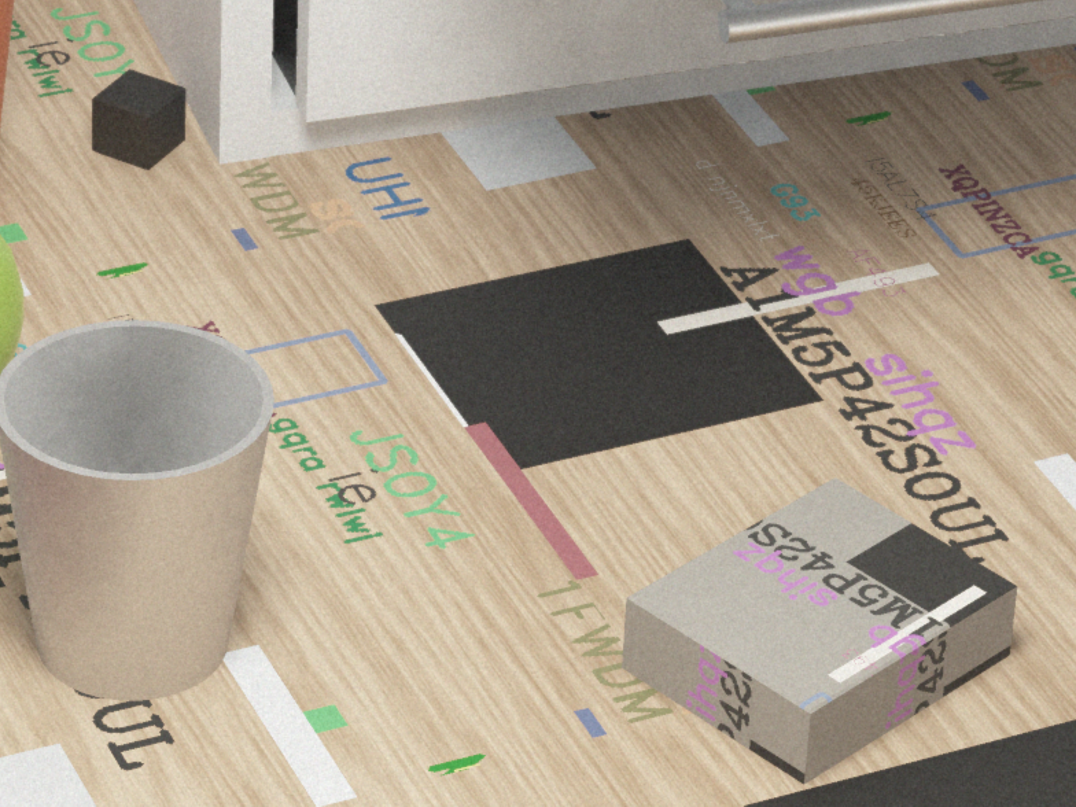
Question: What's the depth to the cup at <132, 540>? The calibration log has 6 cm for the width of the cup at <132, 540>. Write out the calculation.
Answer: True size = 6.0 cm (given)
Edges: (6, 485), (249, 531)
Size in the image = √((249 − 6)² + (531 − 485)²) = 247 px
Focal length ≈ 5360 px
Distance = focal length × true size / size in the image = 5360 × 6.0 / 247 = 130.2 cm
